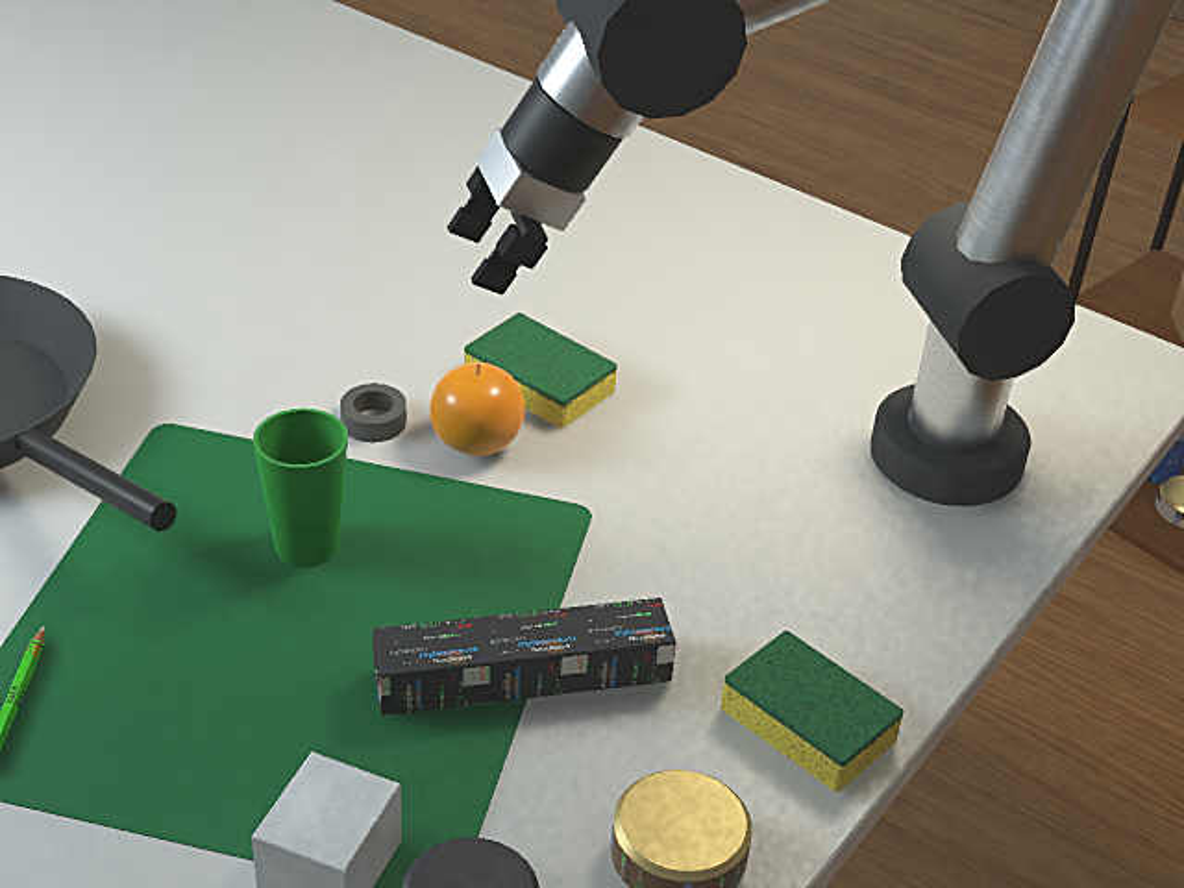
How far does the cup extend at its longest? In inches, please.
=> 4.5
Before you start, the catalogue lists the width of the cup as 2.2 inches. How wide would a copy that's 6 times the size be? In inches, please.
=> 13.2
